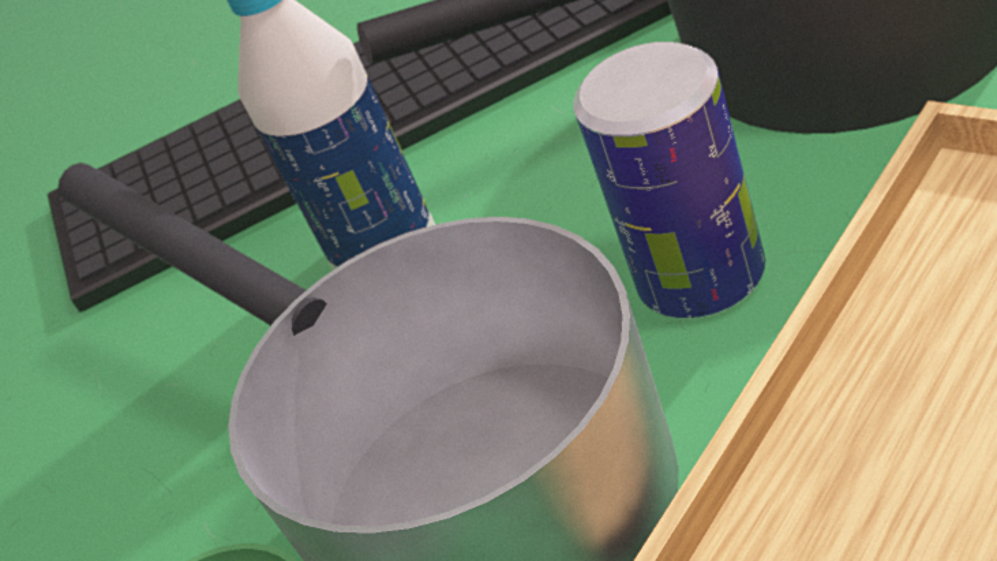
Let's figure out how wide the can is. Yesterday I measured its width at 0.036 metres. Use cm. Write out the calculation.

Physical size ≈ 3.6 cm (given)
No estimate is needed, so the answer is 3.6 cm.
